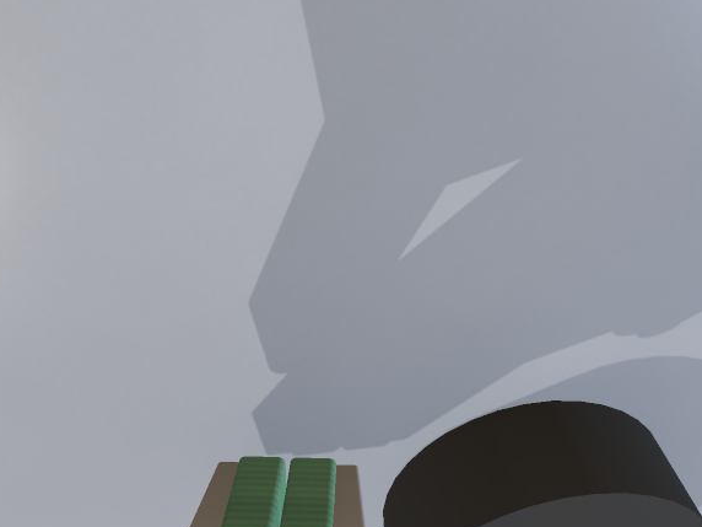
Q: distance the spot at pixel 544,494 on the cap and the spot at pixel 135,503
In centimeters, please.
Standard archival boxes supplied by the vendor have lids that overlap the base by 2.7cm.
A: Around 6.9 cm
